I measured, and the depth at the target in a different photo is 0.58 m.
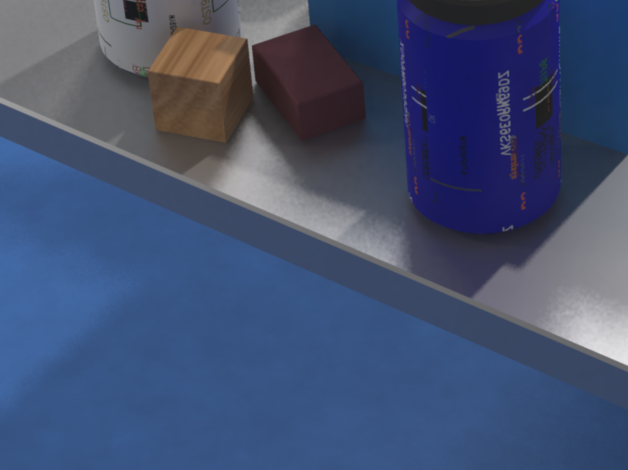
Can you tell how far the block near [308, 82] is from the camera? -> Its depth is about 1.4 m.
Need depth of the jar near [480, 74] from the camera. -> Close to 1.3 m.
